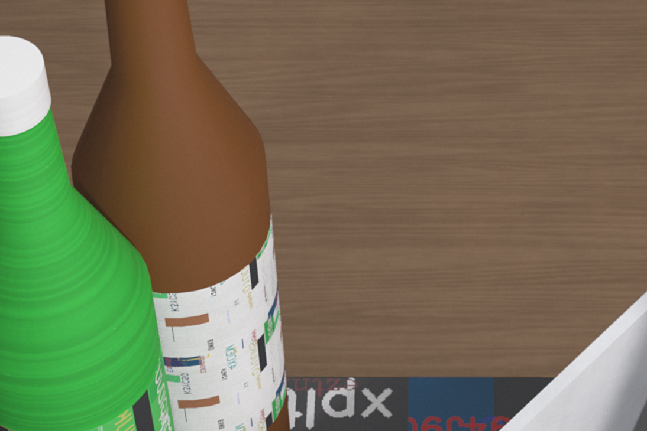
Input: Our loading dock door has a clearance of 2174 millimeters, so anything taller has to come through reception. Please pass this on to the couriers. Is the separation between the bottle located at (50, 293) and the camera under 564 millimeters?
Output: no
